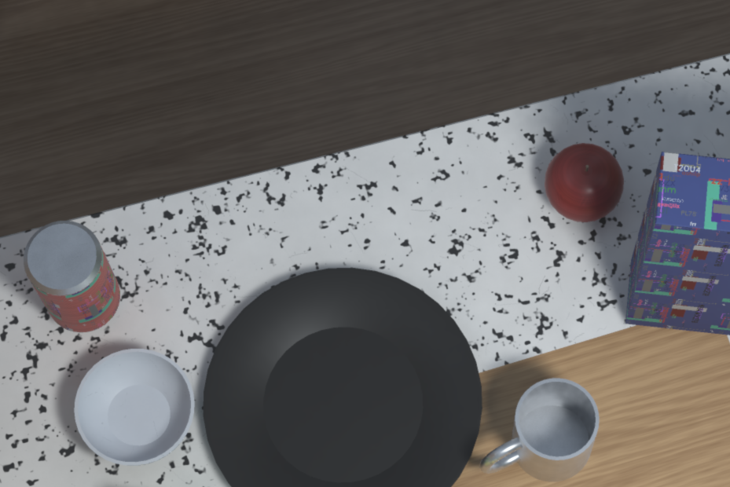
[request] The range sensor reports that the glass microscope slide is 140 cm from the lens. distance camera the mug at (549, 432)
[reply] 191 cm
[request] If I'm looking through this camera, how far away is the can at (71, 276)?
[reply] 184 cm
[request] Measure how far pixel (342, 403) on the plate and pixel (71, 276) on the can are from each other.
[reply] 26 cm
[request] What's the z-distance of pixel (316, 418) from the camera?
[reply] 192 cm
